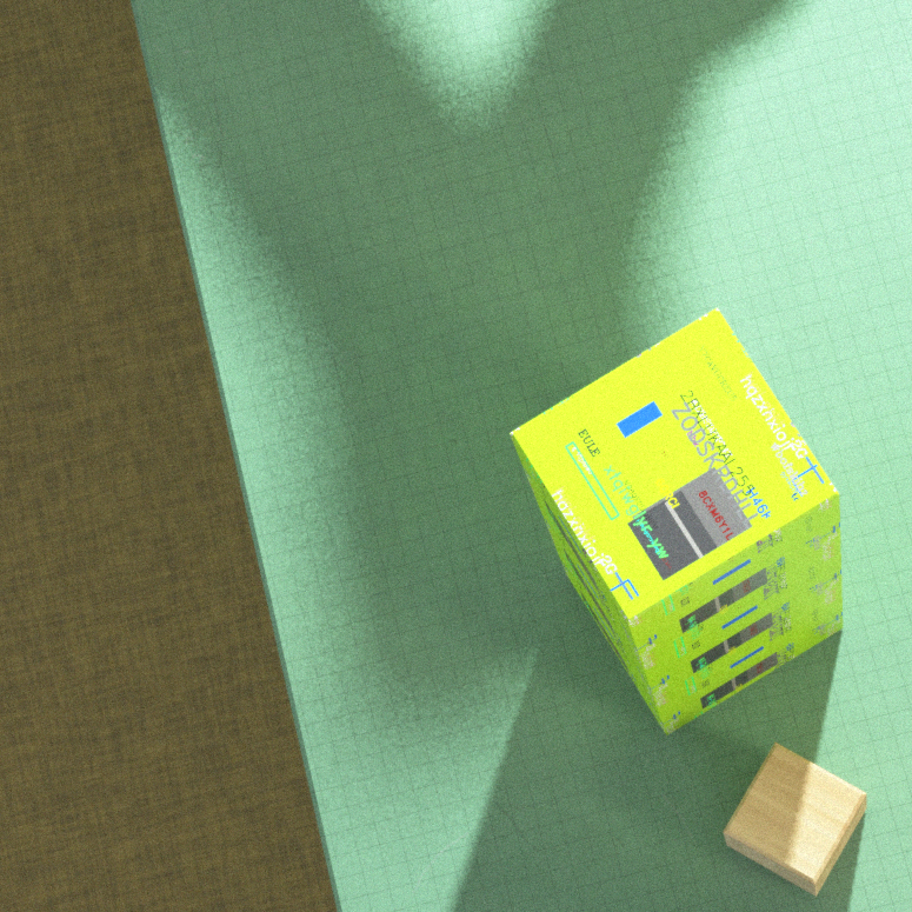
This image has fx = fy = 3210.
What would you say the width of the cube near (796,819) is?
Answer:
Maybe 0.038 metres.
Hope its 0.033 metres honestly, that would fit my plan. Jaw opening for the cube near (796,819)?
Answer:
Something like 0.038 metres.
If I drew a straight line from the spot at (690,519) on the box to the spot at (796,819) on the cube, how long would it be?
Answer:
Estimated: 0.176 metres.
